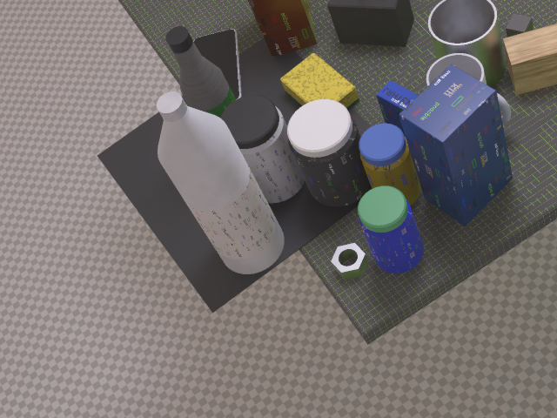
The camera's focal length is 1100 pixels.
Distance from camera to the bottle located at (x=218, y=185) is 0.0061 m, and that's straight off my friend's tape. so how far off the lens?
I think there's been a mix-up: it looks like 1.3 m, not 0.0061 m.
